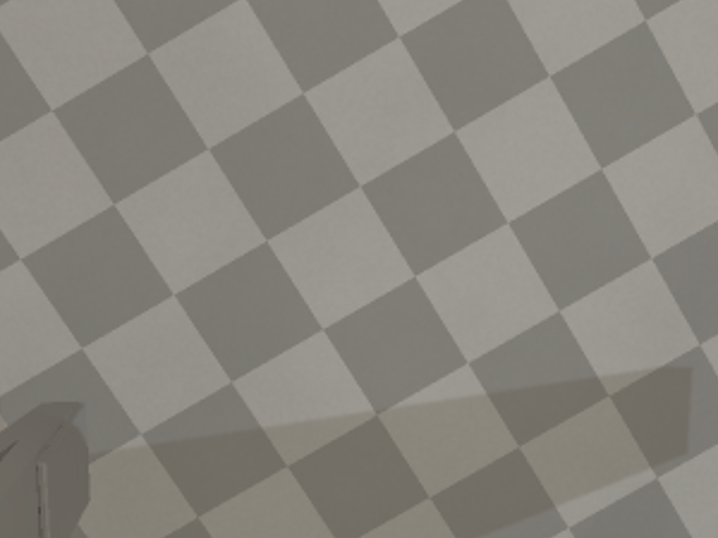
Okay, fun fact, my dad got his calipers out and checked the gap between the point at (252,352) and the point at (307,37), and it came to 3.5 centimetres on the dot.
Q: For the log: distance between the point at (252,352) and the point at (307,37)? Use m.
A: 0.035 metres
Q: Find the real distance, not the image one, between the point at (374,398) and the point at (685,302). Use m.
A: 0.036 metres
